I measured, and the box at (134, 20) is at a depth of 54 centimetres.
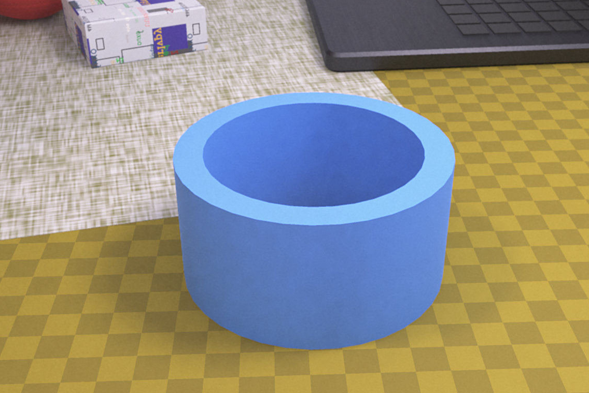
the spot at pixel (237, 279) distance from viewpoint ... 29 centimetres
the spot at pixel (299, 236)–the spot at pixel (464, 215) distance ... 13 centimetres
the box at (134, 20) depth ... 54 centimetres
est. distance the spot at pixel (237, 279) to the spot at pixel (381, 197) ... 6 centimetres
